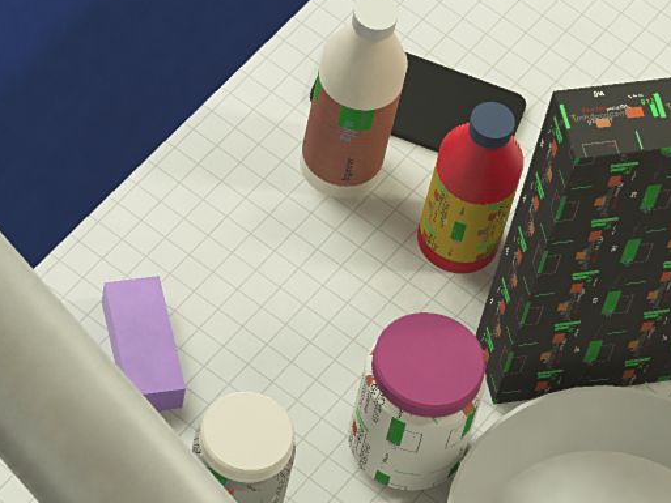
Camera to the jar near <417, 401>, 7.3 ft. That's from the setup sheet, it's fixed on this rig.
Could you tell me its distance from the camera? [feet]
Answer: 7.3 ft.
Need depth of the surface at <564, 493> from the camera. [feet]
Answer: 7.6 ft.
